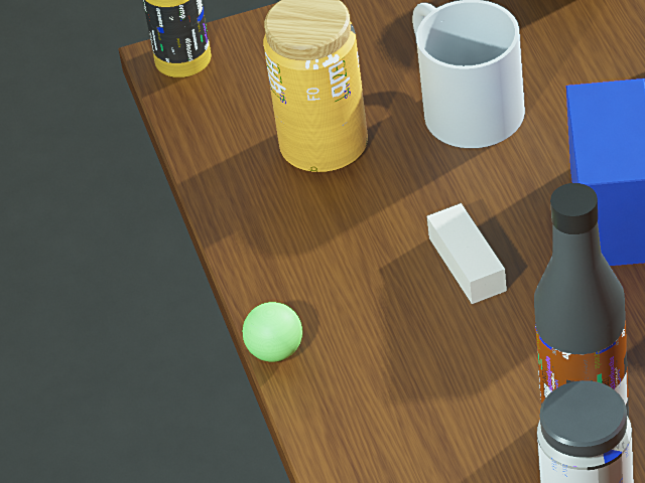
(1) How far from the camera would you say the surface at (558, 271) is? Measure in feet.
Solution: 6.2 ft
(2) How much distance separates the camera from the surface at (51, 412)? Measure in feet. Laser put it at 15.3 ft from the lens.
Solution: 15.3 ft
